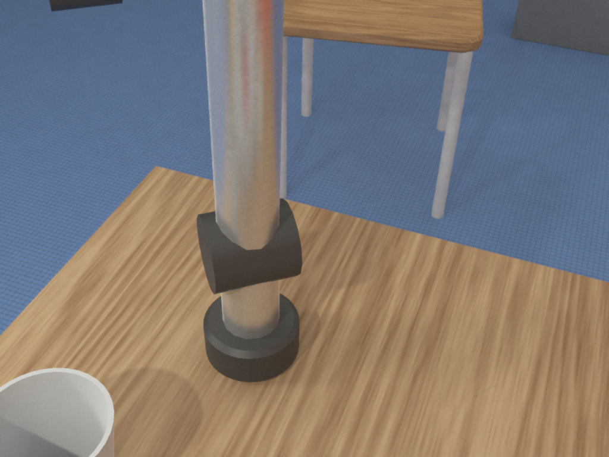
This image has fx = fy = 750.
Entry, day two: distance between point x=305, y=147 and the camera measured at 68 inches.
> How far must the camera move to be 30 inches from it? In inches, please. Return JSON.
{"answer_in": 38}
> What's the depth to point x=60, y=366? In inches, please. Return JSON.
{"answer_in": 19.4}
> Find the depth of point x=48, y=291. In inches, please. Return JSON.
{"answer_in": 21.5}
